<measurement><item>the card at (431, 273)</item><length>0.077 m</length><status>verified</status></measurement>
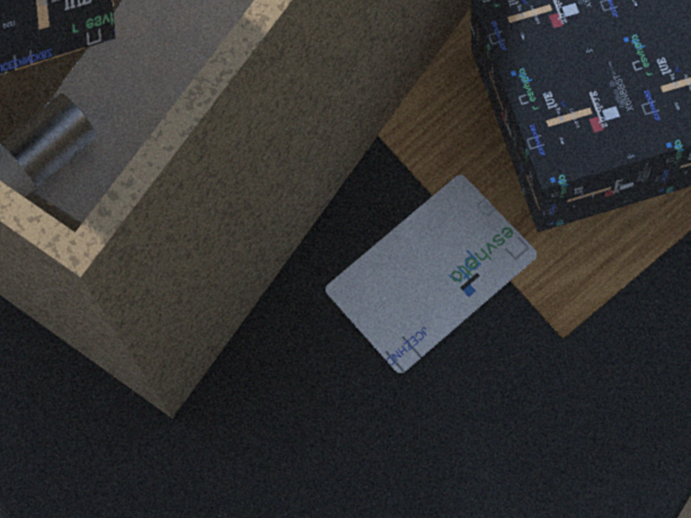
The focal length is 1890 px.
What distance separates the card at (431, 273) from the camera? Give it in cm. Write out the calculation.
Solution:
Real size = 7.7 cm (given)
Edge pixels: (361, 332), (499, 213)
Size in the image = sqrt((499 - 361)^2 + (332 - 213)^2) = 182 px
Distance from the camera = focal length * real size / size in the image = 1890 * 7.7 / 182 = 80.0 cm
